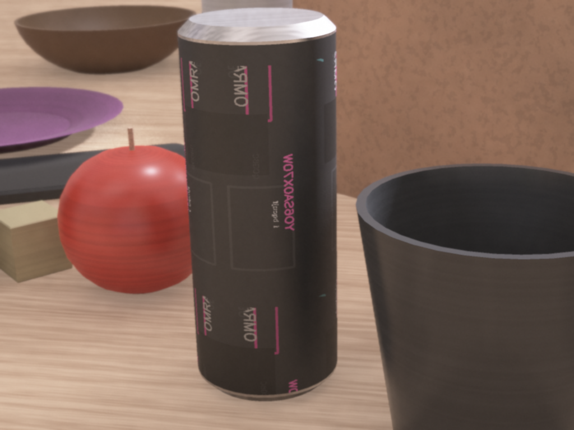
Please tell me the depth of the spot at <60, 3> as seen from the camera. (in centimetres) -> approximately 145.6cm
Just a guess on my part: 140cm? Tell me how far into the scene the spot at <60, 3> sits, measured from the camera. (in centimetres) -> approximately 145.6cm
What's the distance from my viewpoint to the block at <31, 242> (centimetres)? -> approximately 44.1cm
